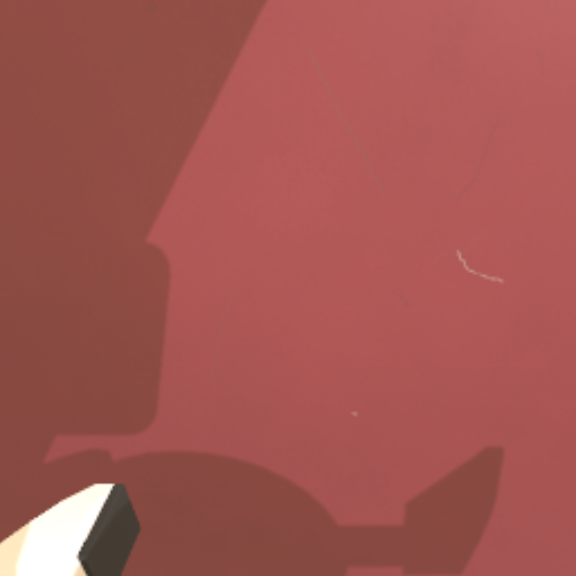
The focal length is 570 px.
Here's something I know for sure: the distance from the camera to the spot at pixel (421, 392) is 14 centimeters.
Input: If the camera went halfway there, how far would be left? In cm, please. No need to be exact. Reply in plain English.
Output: That would be 7 centimeters.
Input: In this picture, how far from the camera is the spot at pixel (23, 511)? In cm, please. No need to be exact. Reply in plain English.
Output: 17 centimeters from the camera.
